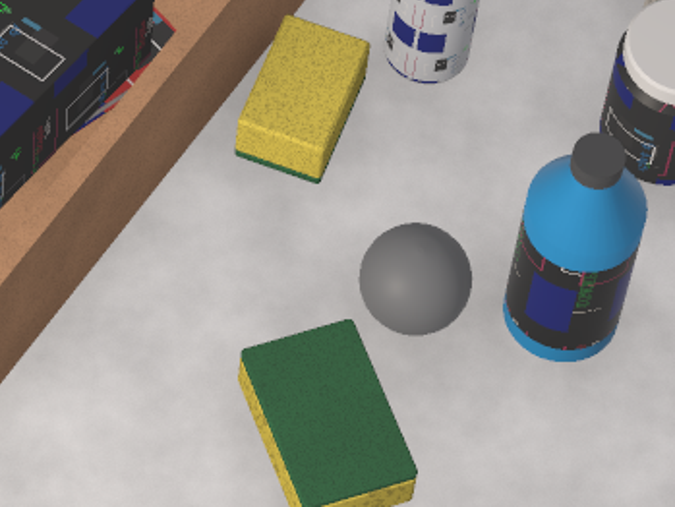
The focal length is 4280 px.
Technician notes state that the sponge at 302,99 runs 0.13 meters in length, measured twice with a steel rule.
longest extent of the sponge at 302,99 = 0.13 meters
